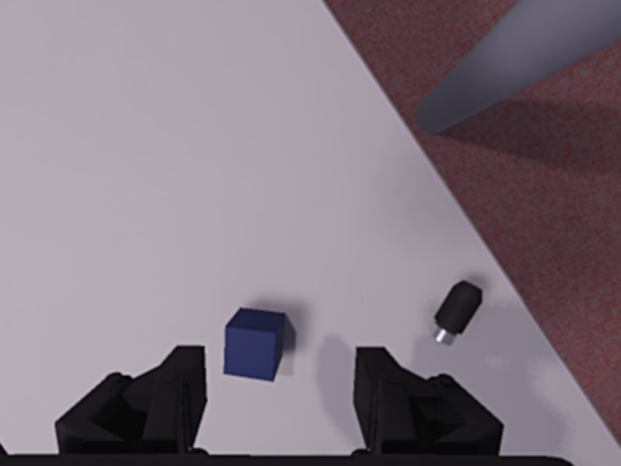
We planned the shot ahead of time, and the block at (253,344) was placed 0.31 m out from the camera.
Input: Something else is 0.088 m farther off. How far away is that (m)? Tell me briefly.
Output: That would be 0.398 m.
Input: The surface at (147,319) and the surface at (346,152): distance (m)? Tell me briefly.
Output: Straight line: 0.285 m.
